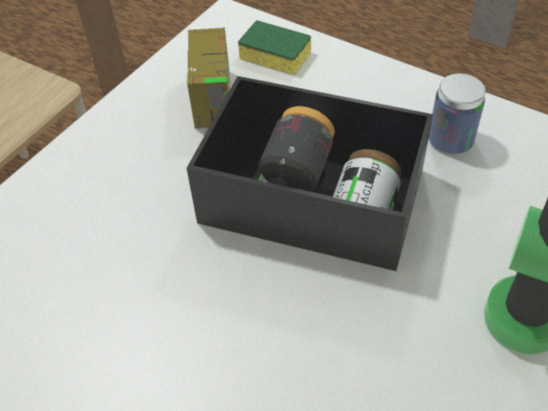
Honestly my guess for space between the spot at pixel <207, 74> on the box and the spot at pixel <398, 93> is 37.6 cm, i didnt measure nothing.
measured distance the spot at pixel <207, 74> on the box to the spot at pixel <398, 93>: 33.7 cm
